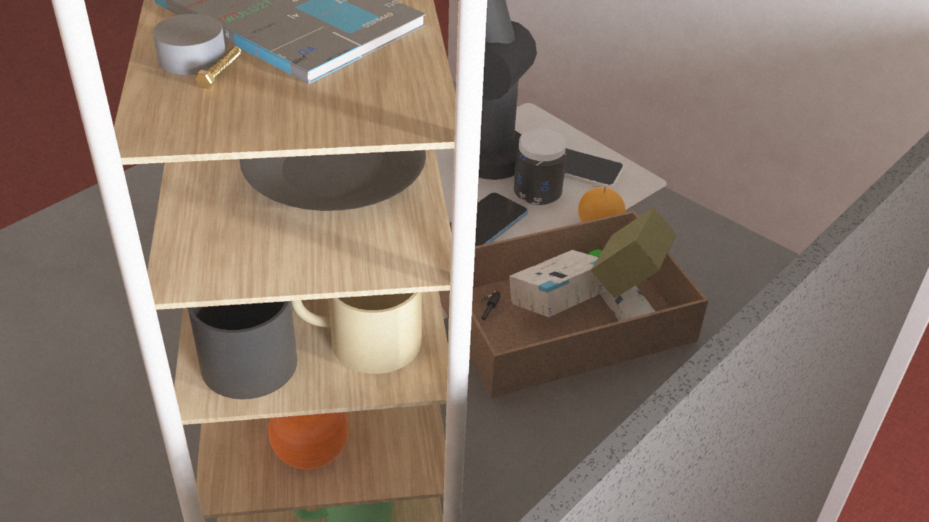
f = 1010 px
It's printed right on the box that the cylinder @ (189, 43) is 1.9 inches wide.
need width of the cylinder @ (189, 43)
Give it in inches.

1.9 inches

